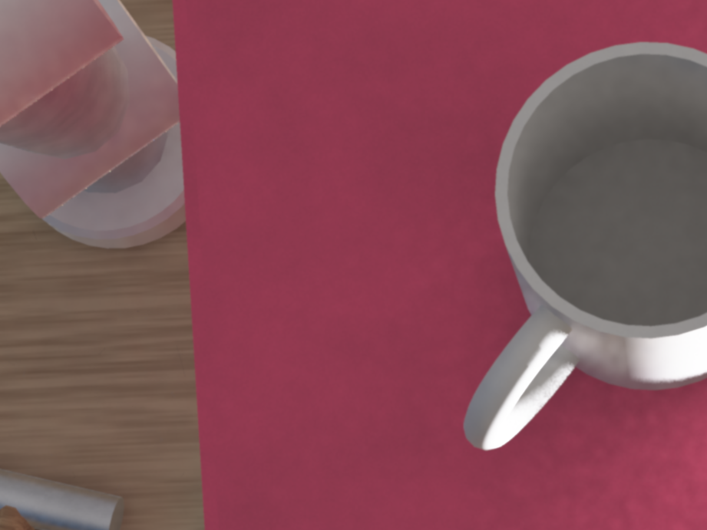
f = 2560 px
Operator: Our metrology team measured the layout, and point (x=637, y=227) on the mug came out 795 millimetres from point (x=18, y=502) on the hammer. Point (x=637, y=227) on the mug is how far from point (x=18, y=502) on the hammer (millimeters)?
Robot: 795 millimetres.
